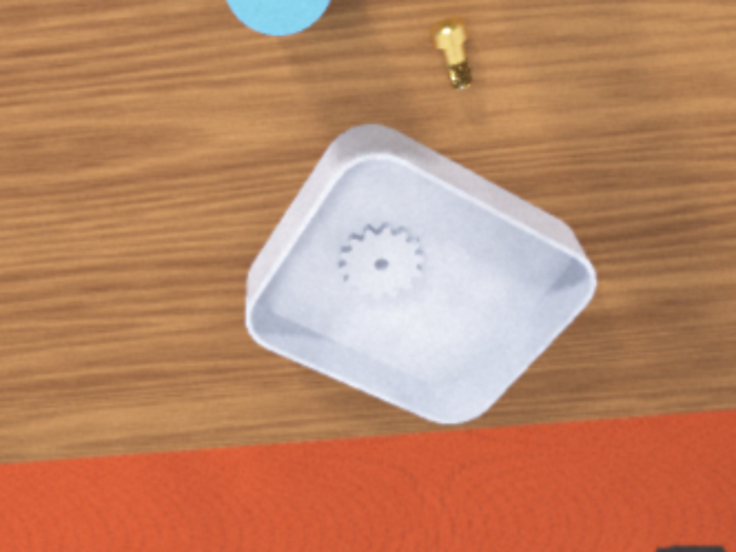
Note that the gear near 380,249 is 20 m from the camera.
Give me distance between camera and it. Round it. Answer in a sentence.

About 20 inches, going by the photo. Is 20 m a typo?

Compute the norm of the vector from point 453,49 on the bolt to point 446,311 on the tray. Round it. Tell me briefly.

Around 7 inches.

